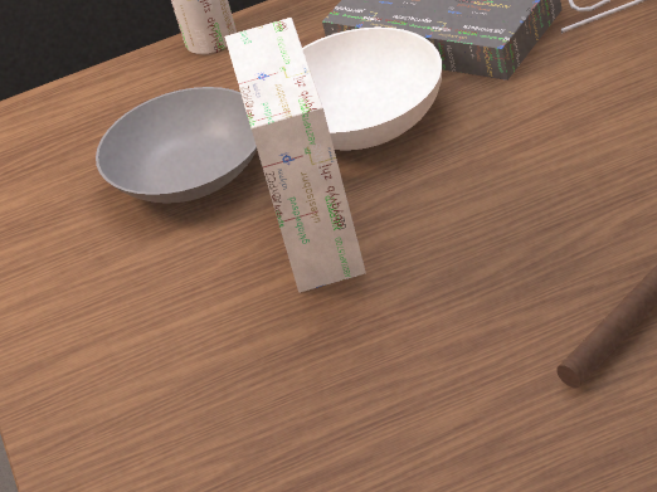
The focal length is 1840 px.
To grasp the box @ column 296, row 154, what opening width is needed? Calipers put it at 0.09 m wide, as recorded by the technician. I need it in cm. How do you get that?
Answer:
Actual span = 9.0 cm, as given
No estimate is needed, so the answer is 9.0 cm.
